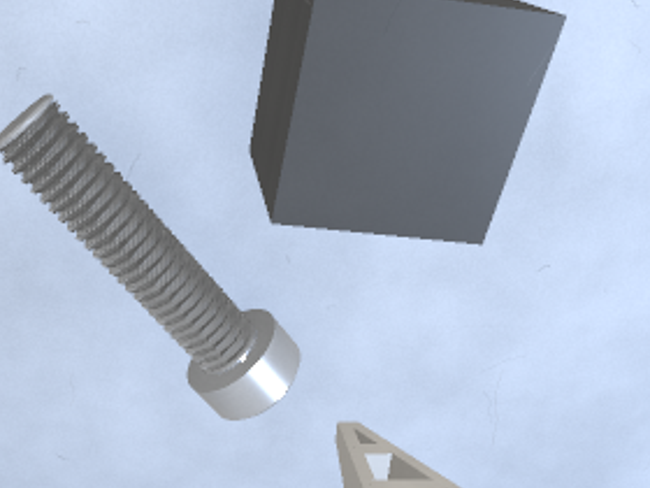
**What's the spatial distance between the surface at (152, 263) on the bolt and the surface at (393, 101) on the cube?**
Approximately 2.8 inches

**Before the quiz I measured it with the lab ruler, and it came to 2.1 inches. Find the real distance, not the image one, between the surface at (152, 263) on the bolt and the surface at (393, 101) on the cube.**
2.1 inches

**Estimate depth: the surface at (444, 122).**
Approximately 4.3 inches

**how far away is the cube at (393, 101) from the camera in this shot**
Approximately 4.1 inches

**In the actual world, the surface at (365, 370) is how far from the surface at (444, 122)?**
Approximately 3.2 inches

